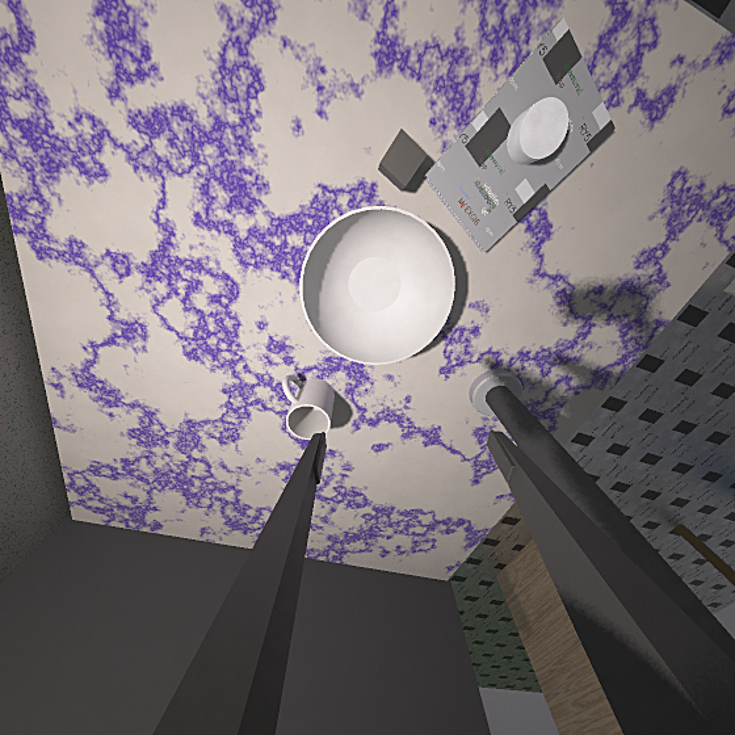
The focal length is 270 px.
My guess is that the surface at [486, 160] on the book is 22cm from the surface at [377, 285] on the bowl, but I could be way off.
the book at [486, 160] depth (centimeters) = 33.5
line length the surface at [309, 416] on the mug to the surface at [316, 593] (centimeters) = 50.2
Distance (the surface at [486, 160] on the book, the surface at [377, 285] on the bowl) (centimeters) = 20.1
